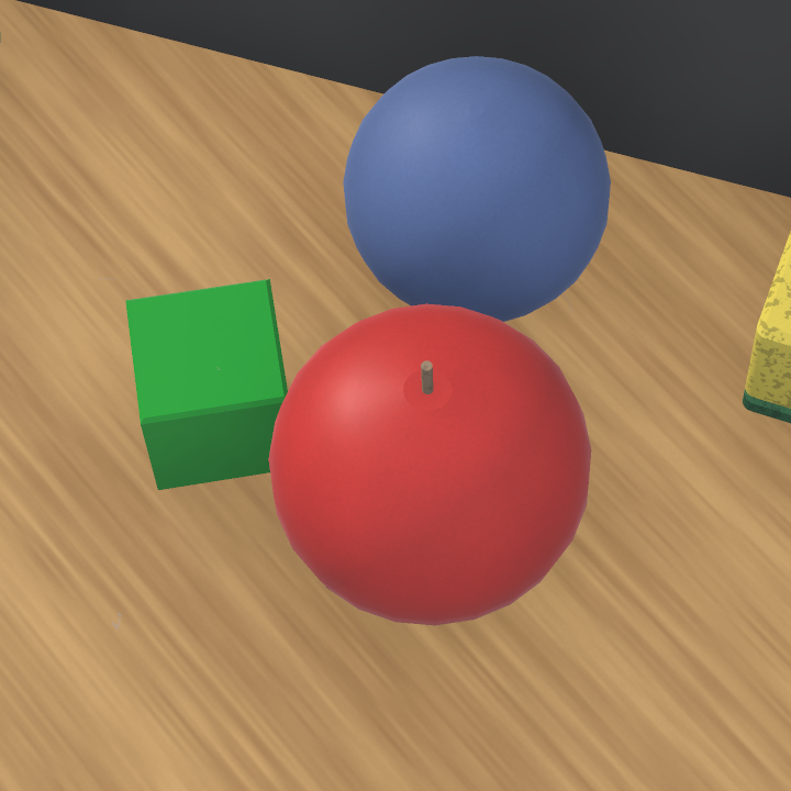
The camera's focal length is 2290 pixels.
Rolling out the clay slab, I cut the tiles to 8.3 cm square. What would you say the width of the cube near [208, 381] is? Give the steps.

Depth ≈ 54.0 cm
Opposite edges: (137, 395), (285, 374)
Span in pixels = √((285 - 137)² + (395 - 374)²) = 149 px
True span = depth × span in pixels / focal length = 54.0 × 149 / 2290 = 3.5 cm
